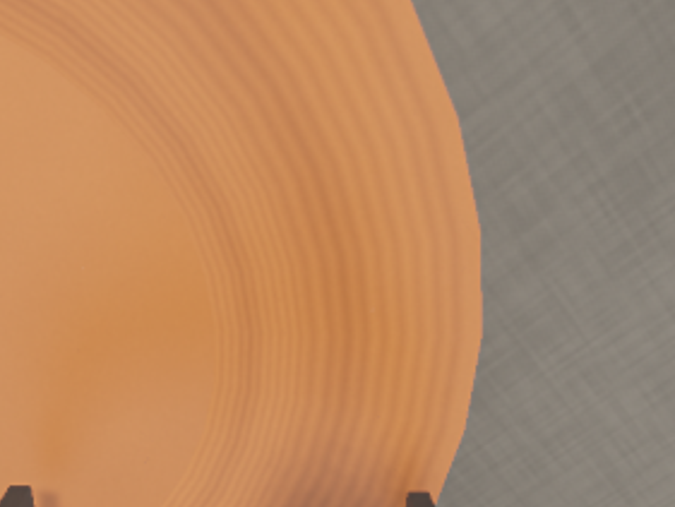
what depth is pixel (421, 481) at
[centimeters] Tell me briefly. Pixel (421, 481) sits about 14.9 cm away.
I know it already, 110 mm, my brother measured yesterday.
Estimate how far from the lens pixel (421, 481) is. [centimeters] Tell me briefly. It's 11 cm.
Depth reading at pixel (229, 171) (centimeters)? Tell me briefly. Depth: 9.4 cm.
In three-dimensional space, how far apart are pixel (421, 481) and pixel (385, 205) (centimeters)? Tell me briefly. It comes to 4.7 cm.
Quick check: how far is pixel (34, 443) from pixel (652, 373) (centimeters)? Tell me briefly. It comes to 10.6 cm.
